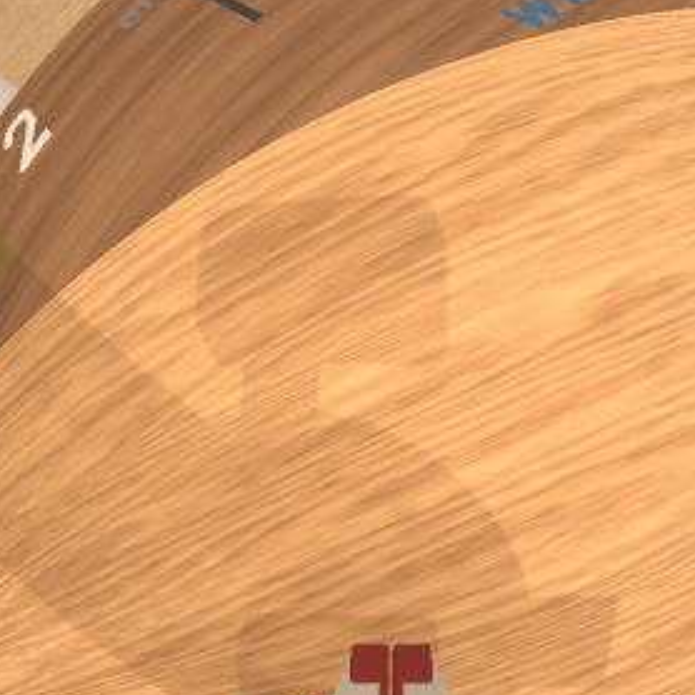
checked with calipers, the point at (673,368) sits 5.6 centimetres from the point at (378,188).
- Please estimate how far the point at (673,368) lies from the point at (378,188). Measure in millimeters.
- 56 millimeters.
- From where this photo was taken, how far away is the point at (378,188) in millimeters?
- 81 millimeters.
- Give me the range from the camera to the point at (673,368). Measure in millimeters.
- 69 millimeters.
